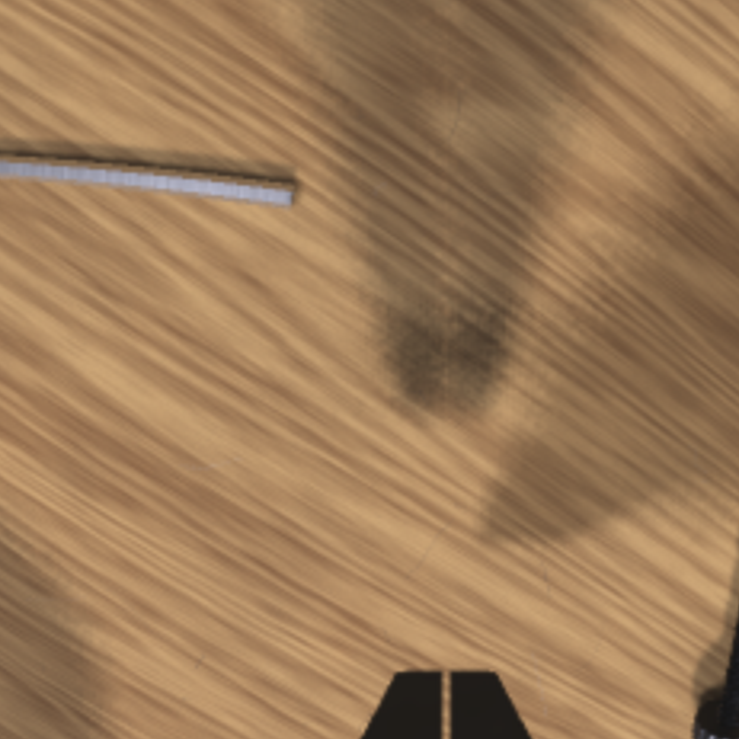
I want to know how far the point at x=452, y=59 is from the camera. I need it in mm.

128 mm.

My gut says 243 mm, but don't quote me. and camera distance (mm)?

128 mm.

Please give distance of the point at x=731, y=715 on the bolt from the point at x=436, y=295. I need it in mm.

97 mm.

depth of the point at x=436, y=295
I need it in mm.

138 mm.

